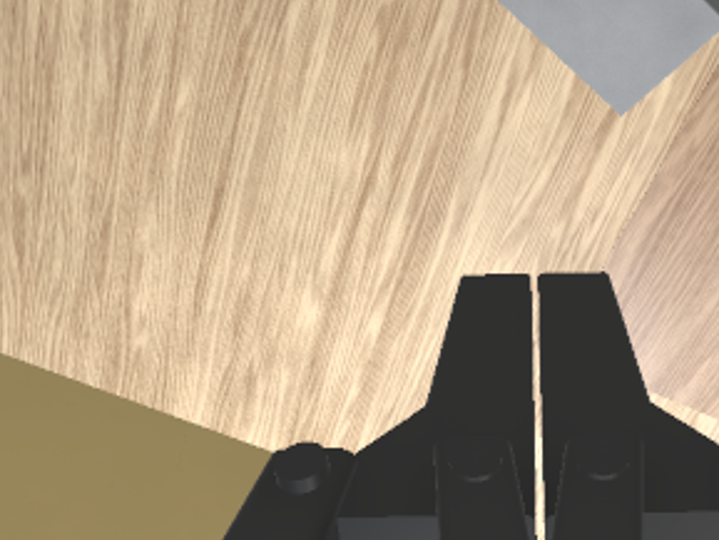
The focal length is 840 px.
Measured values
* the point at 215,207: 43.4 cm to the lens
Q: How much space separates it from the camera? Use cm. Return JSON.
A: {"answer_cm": 43.4}
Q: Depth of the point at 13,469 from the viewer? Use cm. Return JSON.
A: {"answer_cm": 52.7}
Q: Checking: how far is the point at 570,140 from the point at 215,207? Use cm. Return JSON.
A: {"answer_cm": 18.2}
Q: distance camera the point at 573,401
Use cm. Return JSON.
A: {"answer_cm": 6.2}
